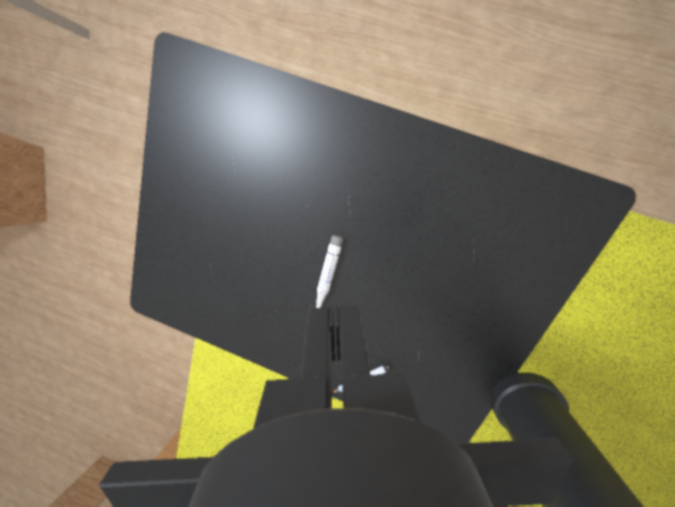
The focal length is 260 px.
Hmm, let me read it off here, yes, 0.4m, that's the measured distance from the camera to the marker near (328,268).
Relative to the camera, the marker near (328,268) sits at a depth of 0.4m.
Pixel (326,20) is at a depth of 1.07m.
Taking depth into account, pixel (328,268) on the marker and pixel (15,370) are 3.098m apart.
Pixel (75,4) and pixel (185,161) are 1.638m apart.
